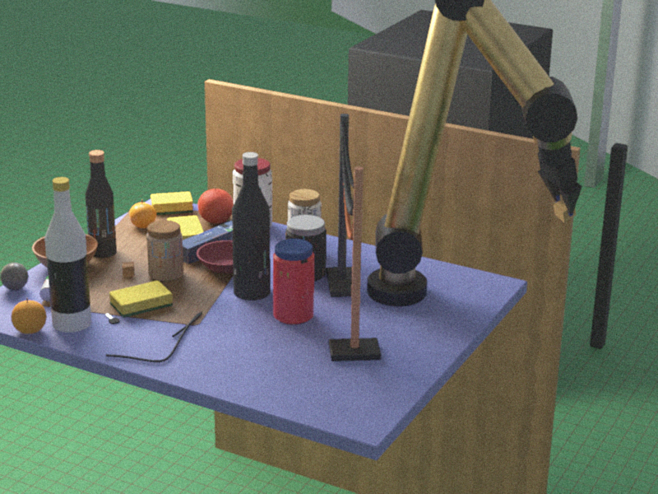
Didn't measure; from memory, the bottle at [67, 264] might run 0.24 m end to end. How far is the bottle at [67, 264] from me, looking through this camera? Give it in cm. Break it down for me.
Actual span ≈ 30.8 cm
Edge pixels: (60, 177), (72, 331)
Span in pixels = sqrt((72 - 60)^2 + (331 - 177)^2) = 154 px
Focal length ≈ 1330 px
Distance from the camera = focal length * actual span / span in pixels = 1330 * 30.8 / 154 = 266.0 cm
